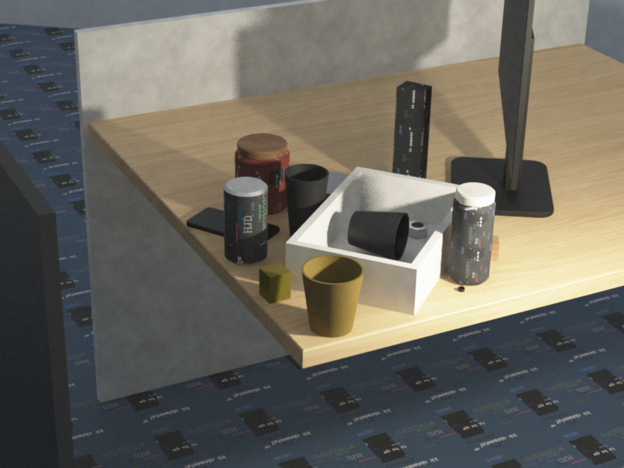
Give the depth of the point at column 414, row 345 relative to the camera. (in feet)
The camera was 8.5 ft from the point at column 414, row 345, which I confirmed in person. 8.5 ft
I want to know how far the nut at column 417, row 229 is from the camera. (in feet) approximately 5.9 ft
